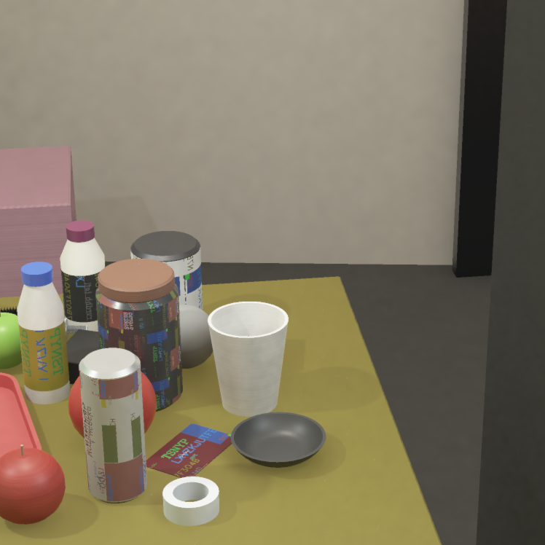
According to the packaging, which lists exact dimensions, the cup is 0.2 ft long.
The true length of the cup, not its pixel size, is 0.2 ft.
